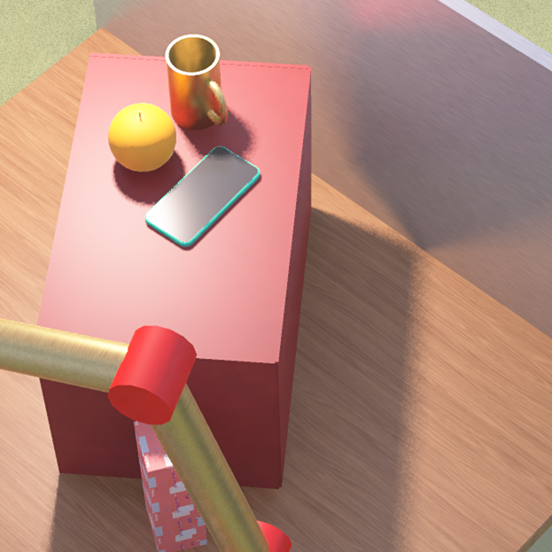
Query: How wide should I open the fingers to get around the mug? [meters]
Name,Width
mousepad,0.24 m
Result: About 0.06 m across.
